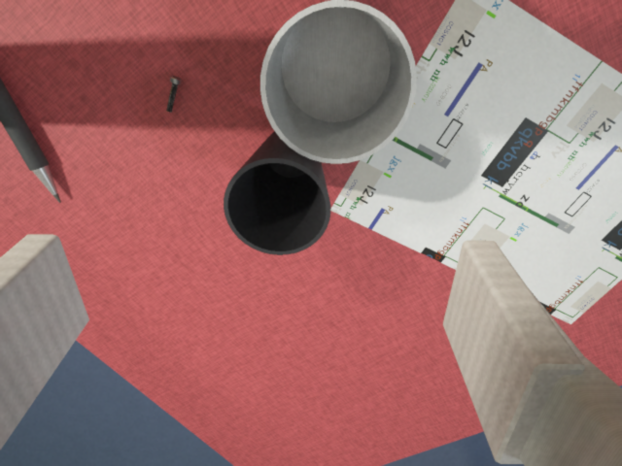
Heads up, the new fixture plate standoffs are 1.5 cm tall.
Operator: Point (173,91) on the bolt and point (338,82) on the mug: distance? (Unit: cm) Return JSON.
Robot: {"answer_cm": 13.4}
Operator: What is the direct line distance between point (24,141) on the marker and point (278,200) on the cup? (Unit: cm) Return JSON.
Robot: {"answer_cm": 22.5}
